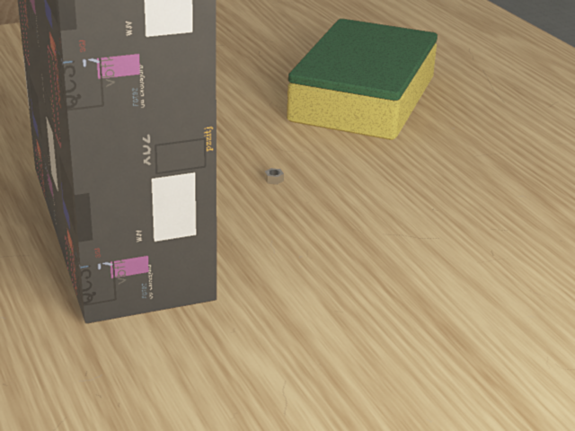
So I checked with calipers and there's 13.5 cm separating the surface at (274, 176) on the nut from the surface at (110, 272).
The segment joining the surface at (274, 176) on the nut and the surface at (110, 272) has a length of 13.5 cm.
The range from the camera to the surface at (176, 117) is 38.9 cm.
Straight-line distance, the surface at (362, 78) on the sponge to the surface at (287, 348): 20.8 cm.
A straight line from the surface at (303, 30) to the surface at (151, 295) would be 33.7 cm long.
